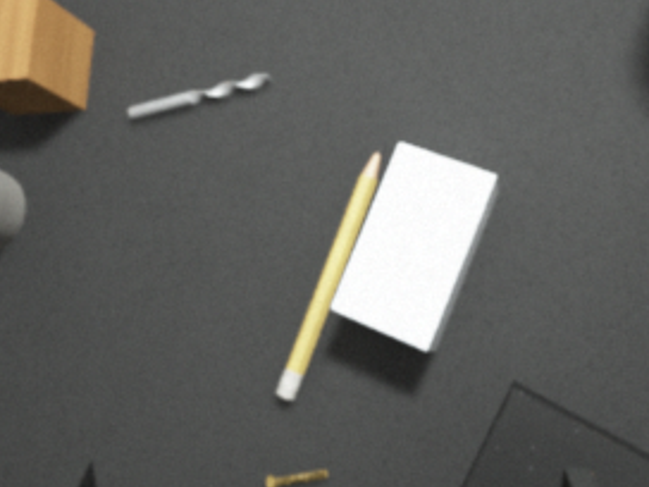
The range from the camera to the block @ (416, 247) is 32 cm.
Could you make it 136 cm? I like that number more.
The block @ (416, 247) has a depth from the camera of 32 cm.
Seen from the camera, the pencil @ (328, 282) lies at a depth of 35 cm.
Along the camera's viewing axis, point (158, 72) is 41 cm out.
